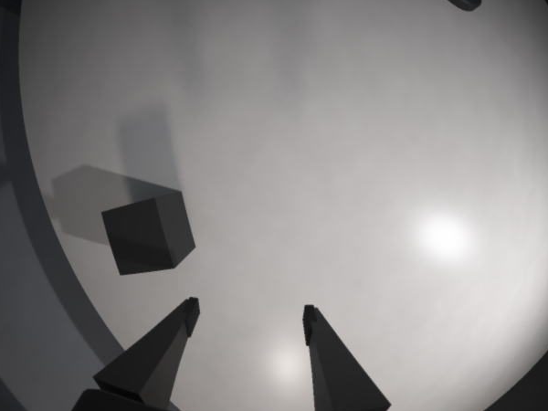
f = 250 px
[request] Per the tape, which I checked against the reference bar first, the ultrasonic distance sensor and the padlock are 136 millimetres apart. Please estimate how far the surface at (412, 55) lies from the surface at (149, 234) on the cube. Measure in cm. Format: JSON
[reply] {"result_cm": 32.7}
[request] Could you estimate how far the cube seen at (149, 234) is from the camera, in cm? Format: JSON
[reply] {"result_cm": 18.2}
